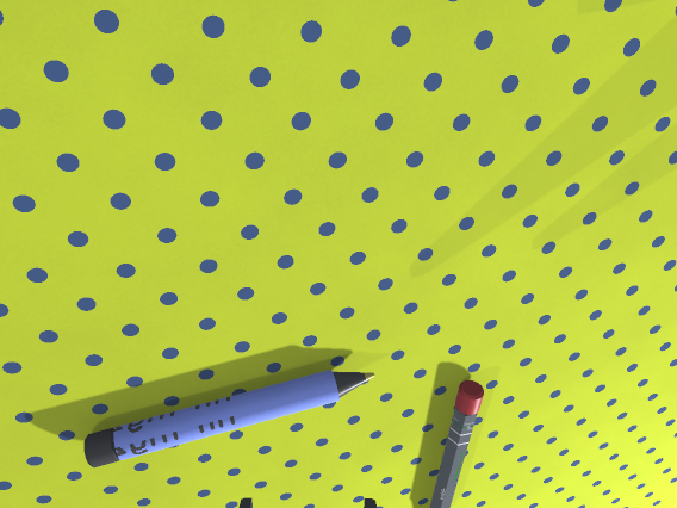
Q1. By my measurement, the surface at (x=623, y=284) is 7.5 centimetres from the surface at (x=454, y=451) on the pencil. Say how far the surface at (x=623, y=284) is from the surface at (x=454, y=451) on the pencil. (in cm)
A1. 7.5 centimetres

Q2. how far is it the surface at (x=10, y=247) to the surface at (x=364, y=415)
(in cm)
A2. Approximately 11.2 centimetres

